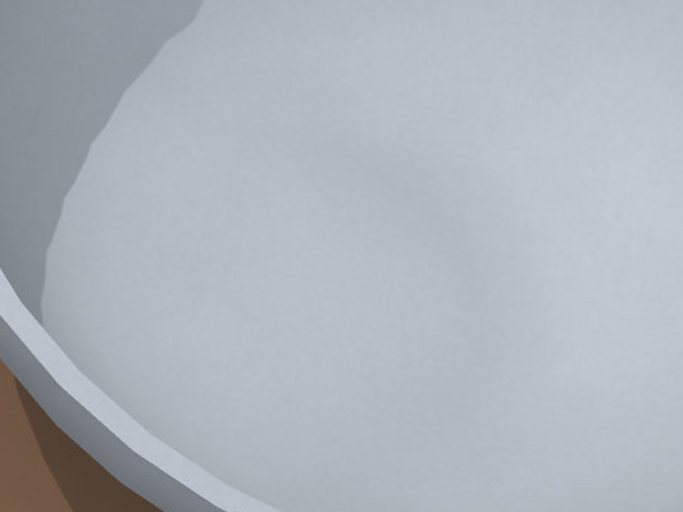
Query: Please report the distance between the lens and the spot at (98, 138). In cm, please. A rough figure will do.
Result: about 36 centimetres
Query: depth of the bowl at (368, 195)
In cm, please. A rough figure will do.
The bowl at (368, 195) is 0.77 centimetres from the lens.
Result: It looks closer to 37 centimetres, so I'd double-check that 0.77 centimetres.
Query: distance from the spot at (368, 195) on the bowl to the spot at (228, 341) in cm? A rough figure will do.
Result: about 3 centimetres
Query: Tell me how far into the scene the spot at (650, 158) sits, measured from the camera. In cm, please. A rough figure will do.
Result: about 38 centimetres
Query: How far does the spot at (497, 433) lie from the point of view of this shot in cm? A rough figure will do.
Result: about 36 centimetres
